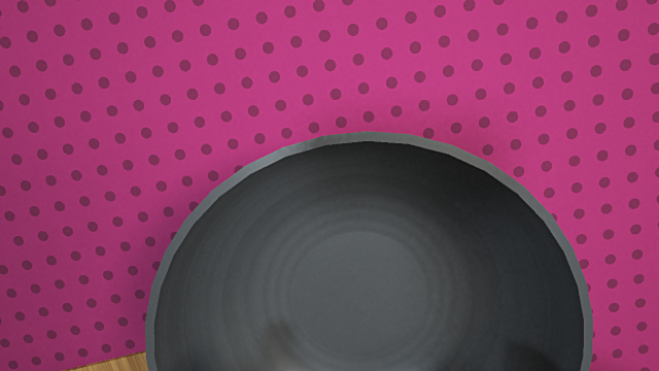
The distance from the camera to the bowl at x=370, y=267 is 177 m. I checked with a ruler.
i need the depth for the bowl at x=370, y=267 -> It looks closer to 177 millimeters, so I'd double-check that 177 m.
